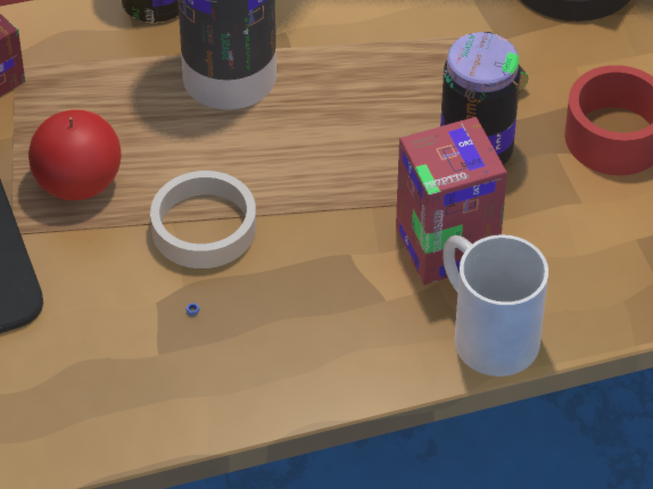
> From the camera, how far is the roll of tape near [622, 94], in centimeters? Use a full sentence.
The depth of the roll of tape near [622, 94] is 202 cm.
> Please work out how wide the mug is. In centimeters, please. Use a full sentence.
The physical width of the mug comes out to 7 cm.
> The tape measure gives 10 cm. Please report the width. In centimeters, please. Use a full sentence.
Edge to edge, the mug spans 10 cm.
